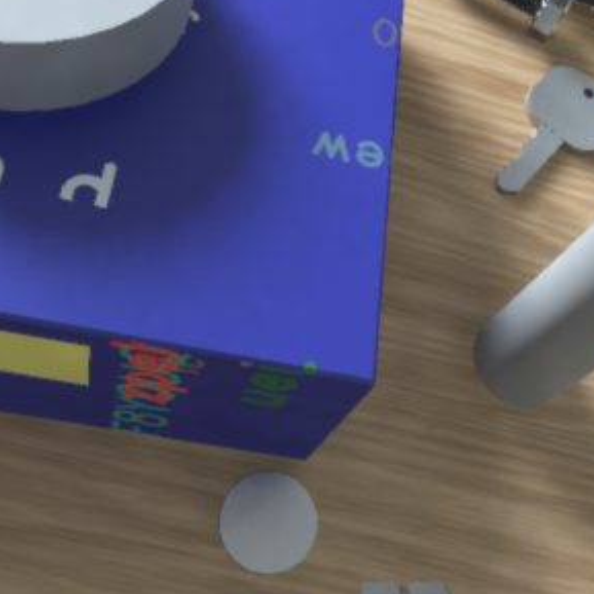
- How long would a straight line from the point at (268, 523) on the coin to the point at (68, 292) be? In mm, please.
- 75 millimeters.
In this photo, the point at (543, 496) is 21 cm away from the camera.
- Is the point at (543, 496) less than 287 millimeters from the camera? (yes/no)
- Yes.
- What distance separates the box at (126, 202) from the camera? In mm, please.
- 155 millimeters.
